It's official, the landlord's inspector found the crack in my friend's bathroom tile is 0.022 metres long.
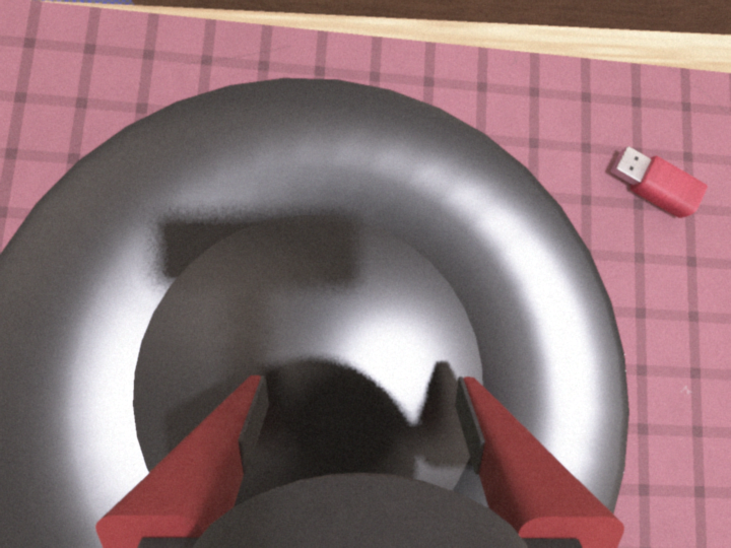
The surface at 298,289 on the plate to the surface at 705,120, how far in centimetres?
About 20.4 cm, straight-line.

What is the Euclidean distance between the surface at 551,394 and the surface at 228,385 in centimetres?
The distance is about 12.6 cm.

